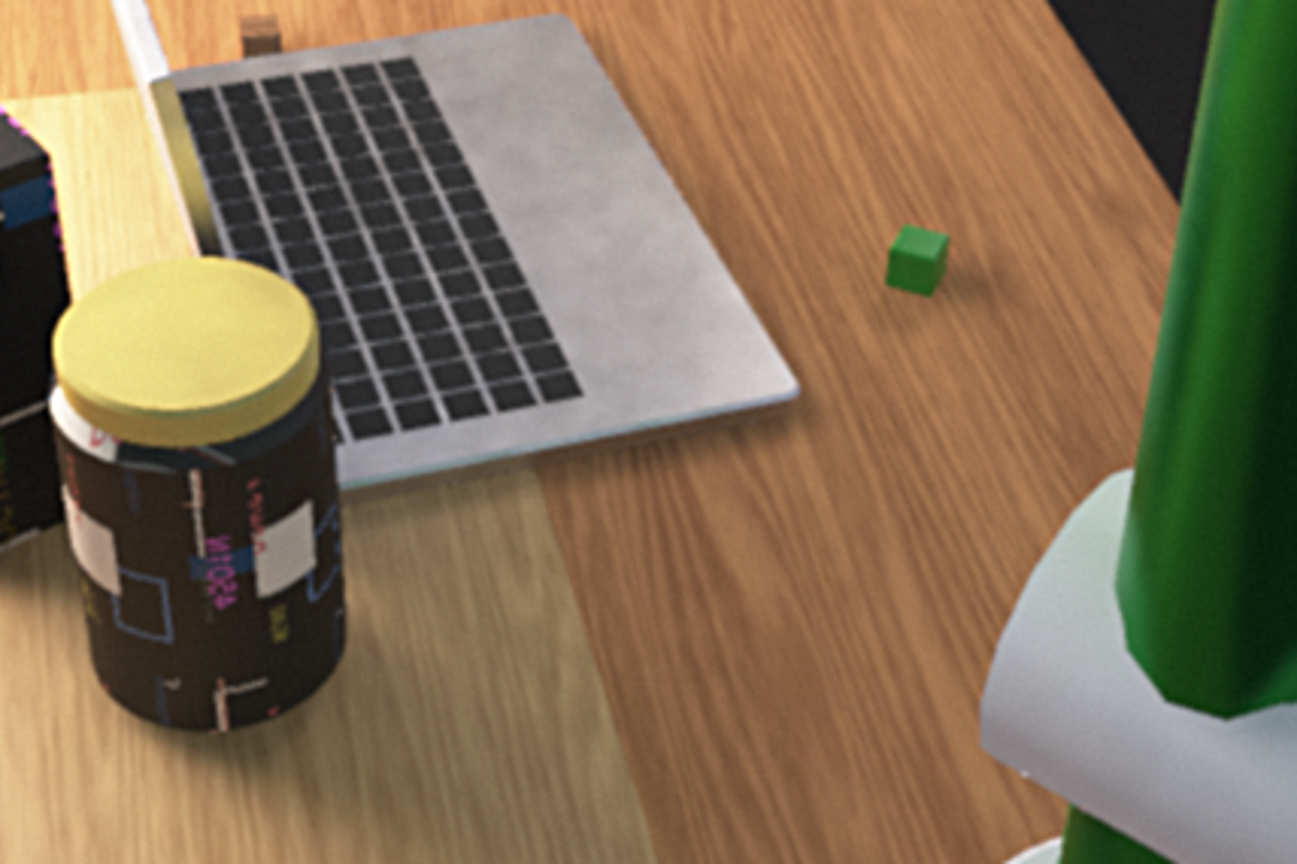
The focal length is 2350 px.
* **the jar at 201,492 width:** 8.5cm
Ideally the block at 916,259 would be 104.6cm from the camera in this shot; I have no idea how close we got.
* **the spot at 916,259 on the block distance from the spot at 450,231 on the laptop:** 19.8cm
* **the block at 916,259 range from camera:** 99cm
